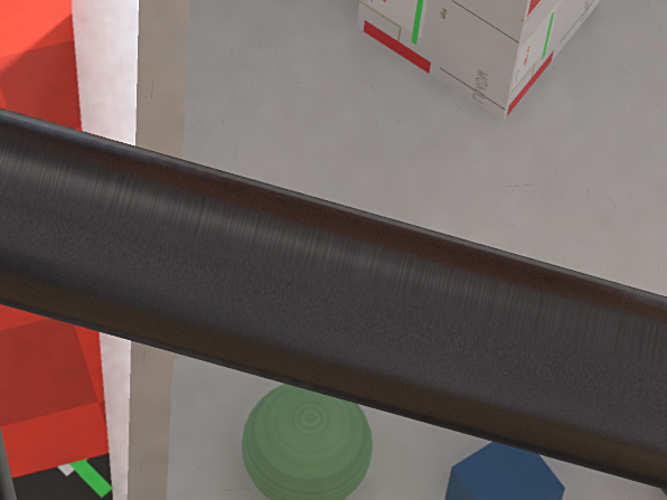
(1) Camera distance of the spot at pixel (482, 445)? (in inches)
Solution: 63.1in
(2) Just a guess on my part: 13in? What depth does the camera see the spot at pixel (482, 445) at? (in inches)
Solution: 63.1in
